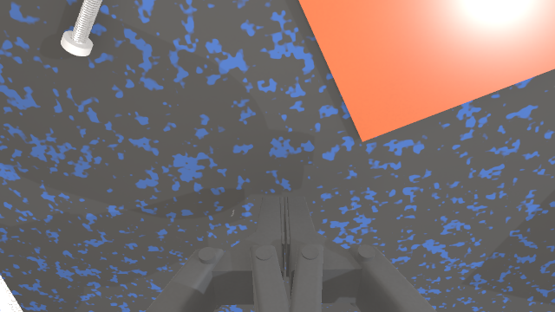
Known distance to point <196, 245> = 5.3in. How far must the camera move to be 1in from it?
4.3in
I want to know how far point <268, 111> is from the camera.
4in
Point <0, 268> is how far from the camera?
5.7in
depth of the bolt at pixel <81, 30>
3.4in
